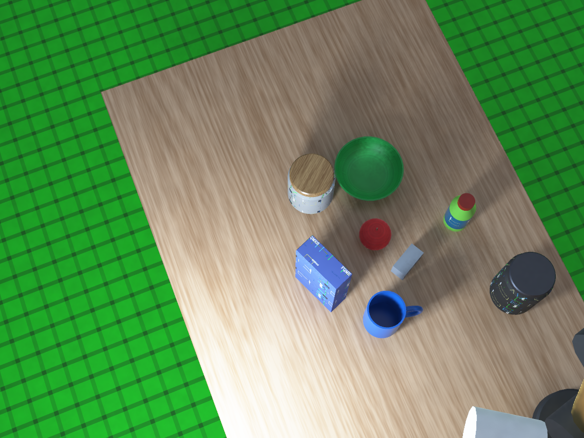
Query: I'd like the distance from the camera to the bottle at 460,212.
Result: About 1.51 m.
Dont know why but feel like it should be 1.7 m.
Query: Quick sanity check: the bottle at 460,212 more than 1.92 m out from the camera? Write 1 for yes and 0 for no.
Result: 0
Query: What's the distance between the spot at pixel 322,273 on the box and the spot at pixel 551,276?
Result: About 0.4 m.
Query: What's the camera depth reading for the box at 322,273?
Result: About 1.38 m.
